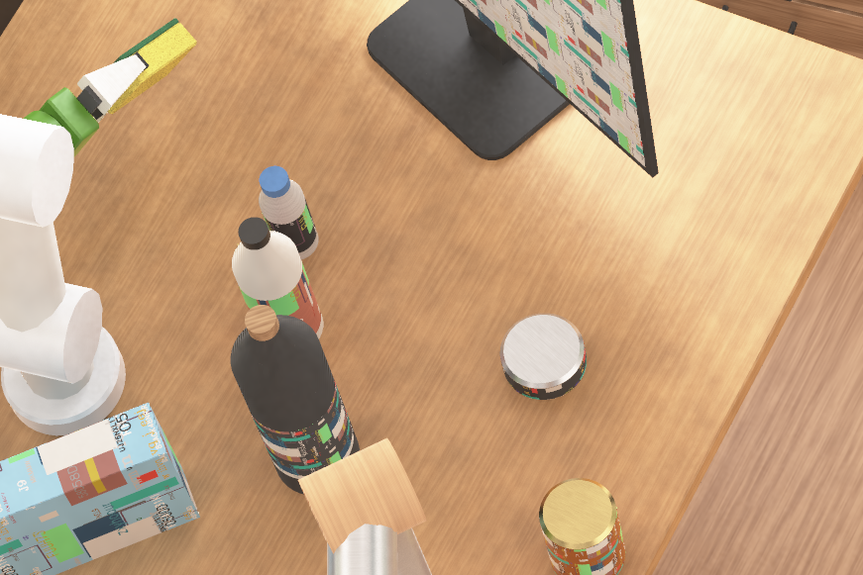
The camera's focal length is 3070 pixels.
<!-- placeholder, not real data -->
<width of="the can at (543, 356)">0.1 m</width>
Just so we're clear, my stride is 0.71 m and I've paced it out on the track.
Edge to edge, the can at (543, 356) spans 0.09 m.
